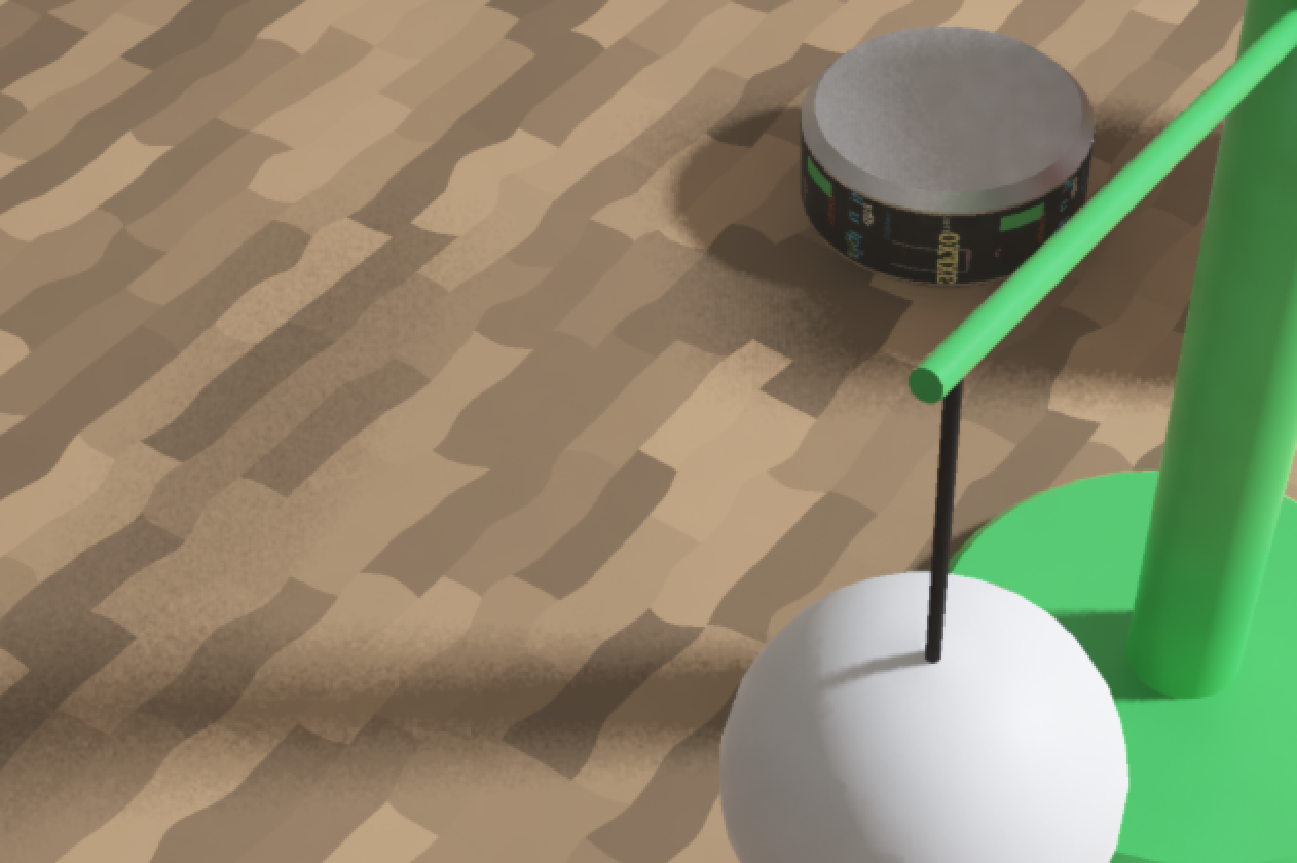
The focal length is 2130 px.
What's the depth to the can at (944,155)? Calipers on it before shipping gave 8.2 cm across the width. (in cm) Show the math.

True size ≈ 8.2 cm, as given
Opposite edges: (802, 157), (1090, 157)
Size in the image = 1090 - 802 = 288 px
Depth = focal length · true size / size in the image = 2130 · 8.2 / 288 = 60.6 cm
